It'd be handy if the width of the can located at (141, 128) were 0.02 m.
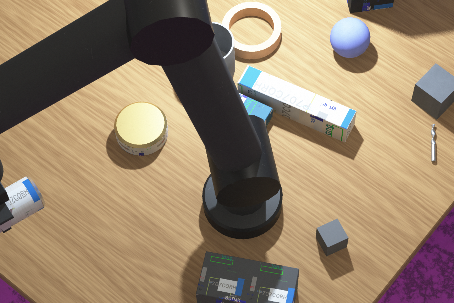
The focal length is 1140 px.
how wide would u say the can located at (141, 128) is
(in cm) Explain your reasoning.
Distance: about 182.0 cm
Edge pixels: (115, 133), (167, 124)
Apparent span = sqrt((167 - 115)^2 + (133 - 124)^2) = 53 px
Actual span = distance * apparent span / focal length = 182.0 * 53 / 1140 = 8.5 cm
